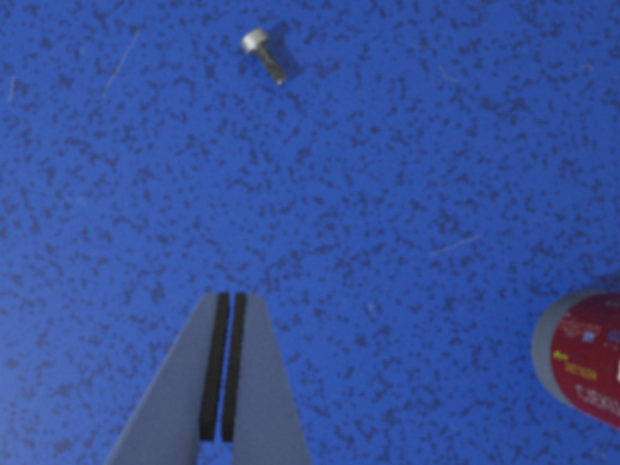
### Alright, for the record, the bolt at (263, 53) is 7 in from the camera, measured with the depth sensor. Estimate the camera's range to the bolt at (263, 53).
7 in

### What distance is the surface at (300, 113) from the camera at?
approx. 7.3 in

